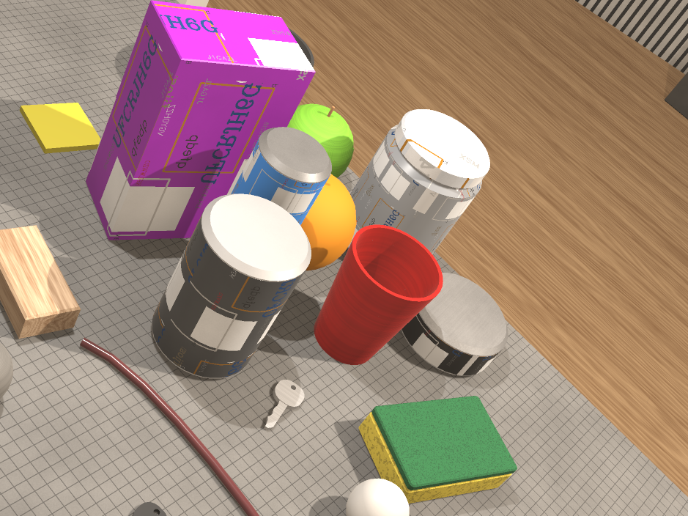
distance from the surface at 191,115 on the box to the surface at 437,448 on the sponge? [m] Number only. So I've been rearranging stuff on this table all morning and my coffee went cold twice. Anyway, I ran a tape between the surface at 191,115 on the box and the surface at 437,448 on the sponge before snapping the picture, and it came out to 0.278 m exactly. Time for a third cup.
0.278
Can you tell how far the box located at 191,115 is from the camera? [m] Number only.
0.611
